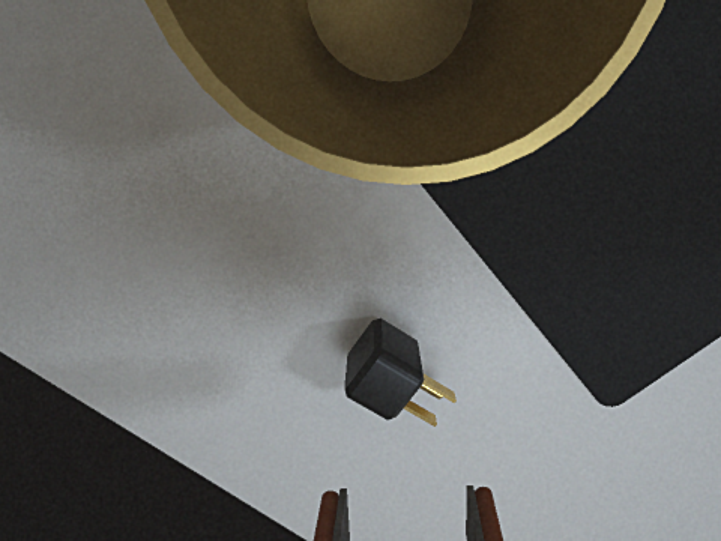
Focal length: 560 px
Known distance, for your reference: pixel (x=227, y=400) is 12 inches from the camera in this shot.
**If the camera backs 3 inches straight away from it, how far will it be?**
Going by the figure you gave, it's 15 inches.

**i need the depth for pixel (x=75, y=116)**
It's 10.2 inches away.

